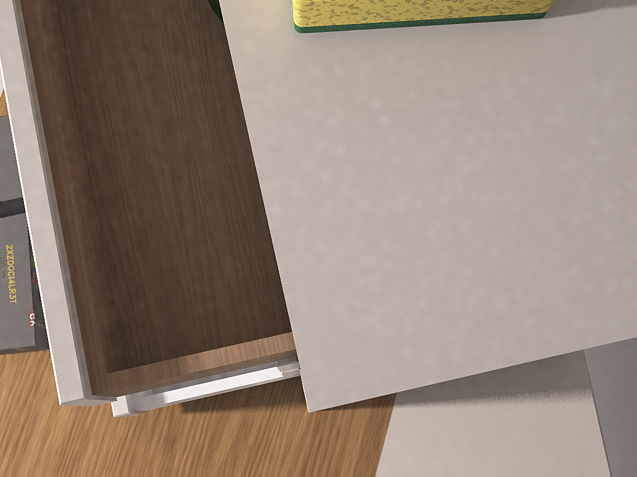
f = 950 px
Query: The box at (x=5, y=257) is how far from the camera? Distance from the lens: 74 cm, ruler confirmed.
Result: 74 cm.
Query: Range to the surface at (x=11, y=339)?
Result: 73 cm.
